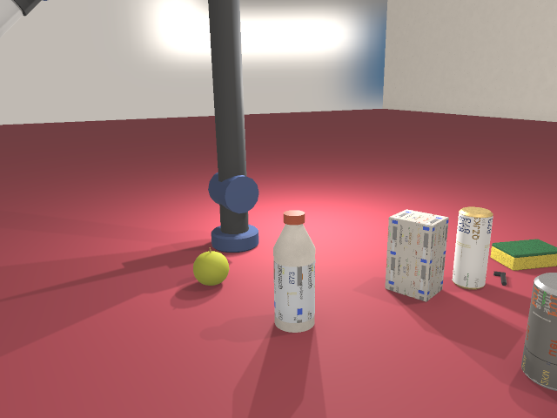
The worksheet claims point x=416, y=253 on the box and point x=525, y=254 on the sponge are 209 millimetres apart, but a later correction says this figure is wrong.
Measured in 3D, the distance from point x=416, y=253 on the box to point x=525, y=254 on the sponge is 263 millimetres.
